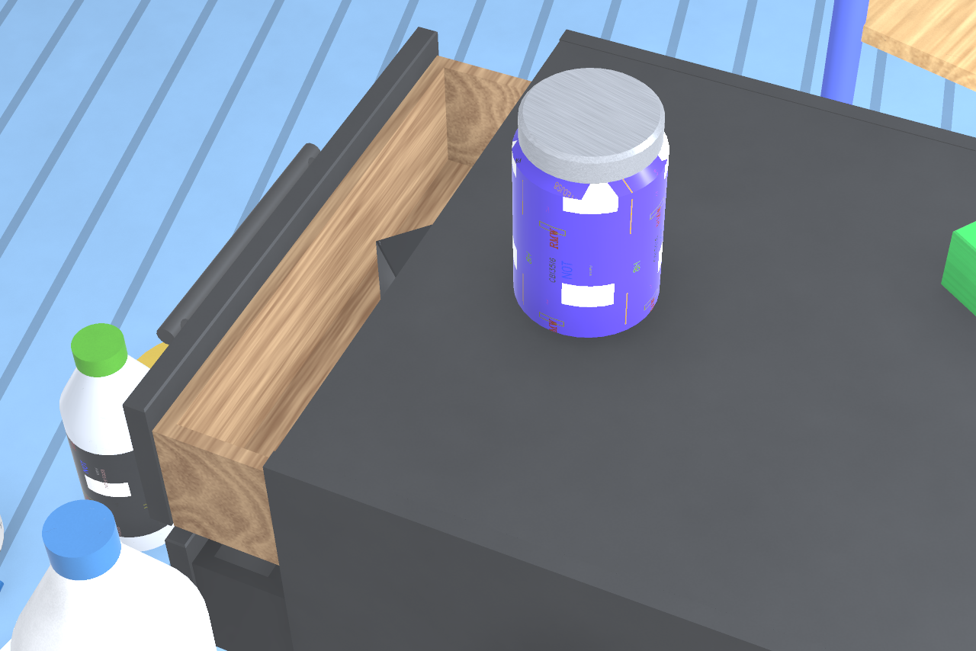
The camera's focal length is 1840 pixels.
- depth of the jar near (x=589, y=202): 30.3 inches.
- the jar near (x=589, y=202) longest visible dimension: 4.8 inches.
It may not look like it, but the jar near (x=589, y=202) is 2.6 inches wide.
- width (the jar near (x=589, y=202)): 2.6 inches.
